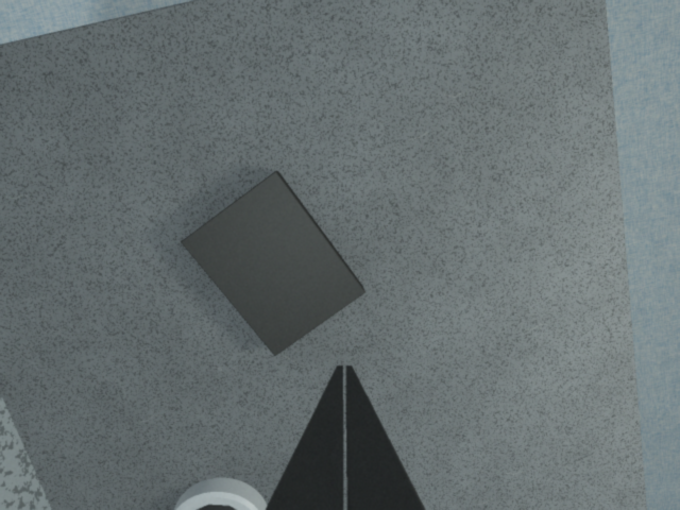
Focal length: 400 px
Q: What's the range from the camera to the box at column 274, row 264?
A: 31 cm.
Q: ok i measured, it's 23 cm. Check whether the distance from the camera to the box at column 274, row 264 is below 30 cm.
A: Yes.
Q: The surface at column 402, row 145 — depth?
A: 24 cm.
